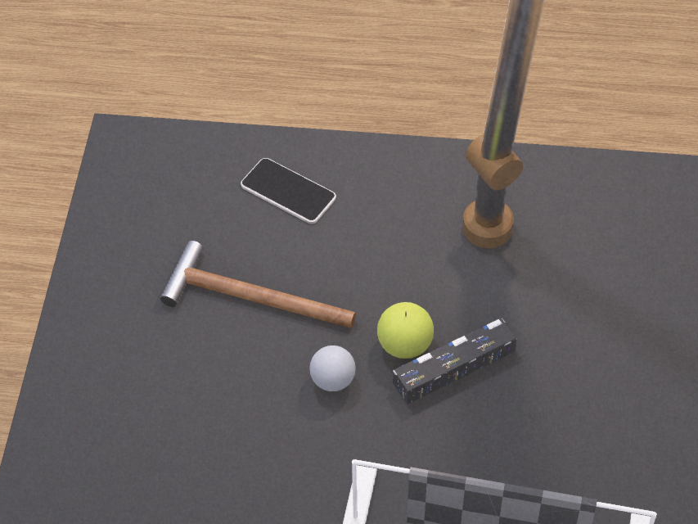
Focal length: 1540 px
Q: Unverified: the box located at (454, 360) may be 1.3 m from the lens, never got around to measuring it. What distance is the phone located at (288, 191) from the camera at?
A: 2.47 m.
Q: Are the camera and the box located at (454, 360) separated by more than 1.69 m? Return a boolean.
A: True
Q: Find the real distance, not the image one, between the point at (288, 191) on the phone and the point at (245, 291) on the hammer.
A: 0.21 m.
